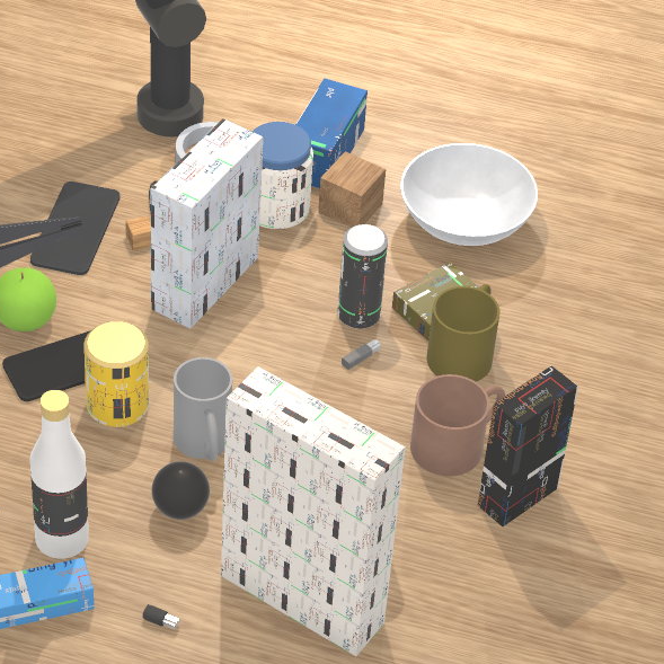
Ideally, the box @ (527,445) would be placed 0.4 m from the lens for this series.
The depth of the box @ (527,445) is 2.46 m.
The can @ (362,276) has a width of 0.05 m.
